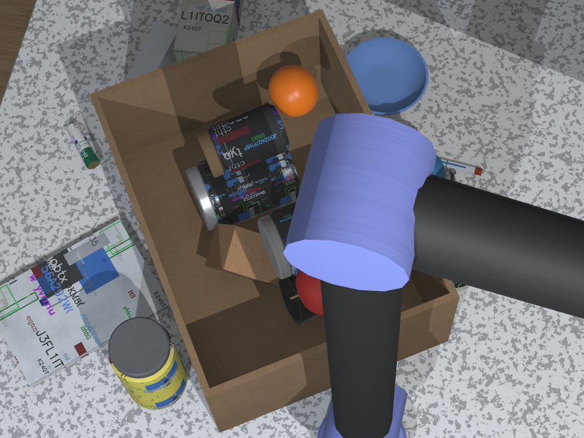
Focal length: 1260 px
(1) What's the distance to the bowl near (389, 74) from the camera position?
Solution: 1.682 metres
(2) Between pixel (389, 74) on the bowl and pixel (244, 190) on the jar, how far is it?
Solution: 0.285 metres
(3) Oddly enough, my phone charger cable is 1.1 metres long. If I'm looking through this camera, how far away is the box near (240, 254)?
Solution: 1.504 metres
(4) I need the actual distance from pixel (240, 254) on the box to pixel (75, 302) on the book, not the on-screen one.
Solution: 0.227 metres
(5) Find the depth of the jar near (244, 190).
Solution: 1.539 metres
